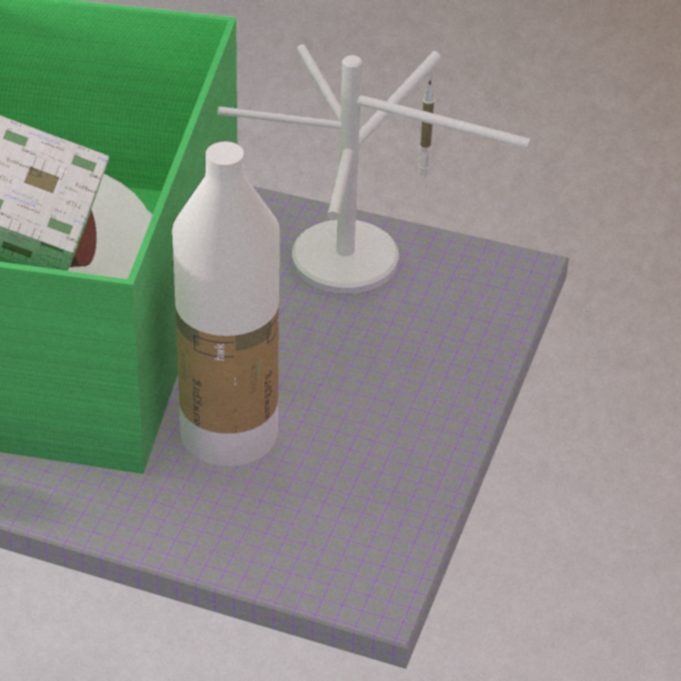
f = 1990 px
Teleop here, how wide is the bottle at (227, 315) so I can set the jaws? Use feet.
0.3 ft or so.
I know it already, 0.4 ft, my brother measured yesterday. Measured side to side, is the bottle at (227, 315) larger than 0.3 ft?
yes
